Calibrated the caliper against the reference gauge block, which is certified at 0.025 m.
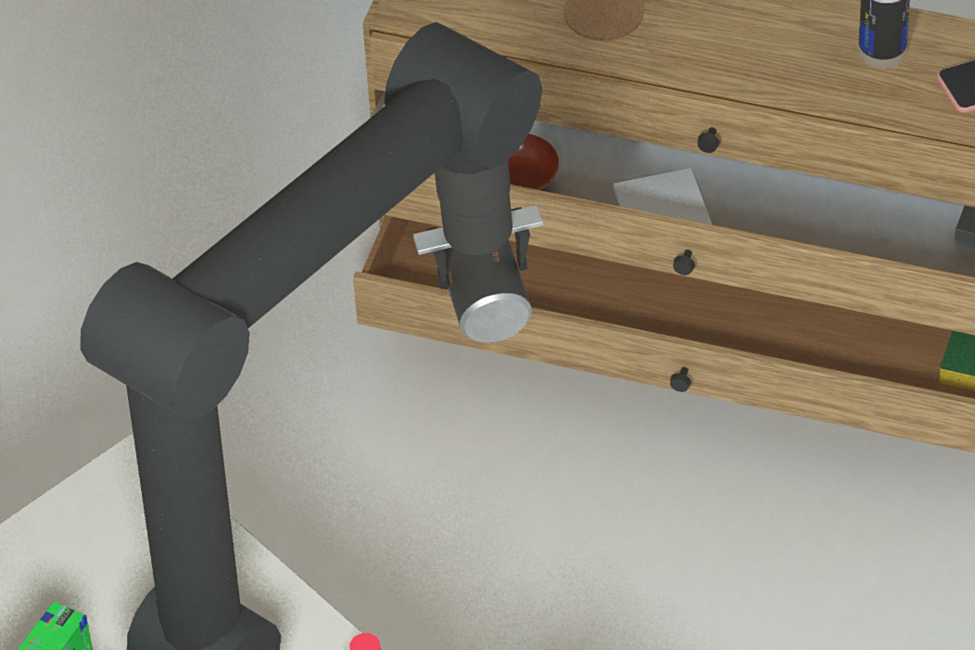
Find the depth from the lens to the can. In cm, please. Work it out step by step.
Real span: about 7.3 cm
Edges: (451, 301), (521, 279)
Span in pixels = sqrt((521 - 451)^2 + (301 - 279)^2) = 73 px
Focal length: about 3900 px
Distance = focal length * real span / span in pixels = 3900 * 7.3 / 73 = 390.0 cm
